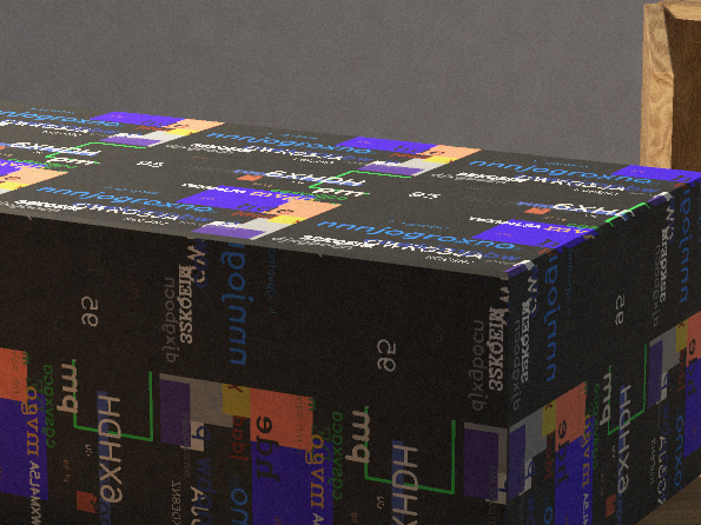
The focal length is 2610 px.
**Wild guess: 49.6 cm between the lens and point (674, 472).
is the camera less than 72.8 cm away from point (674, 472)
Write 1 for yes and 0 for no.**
1

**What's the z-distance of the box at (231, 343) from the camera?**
About 45.9 cm.

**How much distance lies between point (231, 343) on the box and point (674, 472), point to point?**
Roughly 10.1 cm in a straight line.

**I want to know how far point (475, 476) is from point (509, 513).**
About 0.9 cm apart.

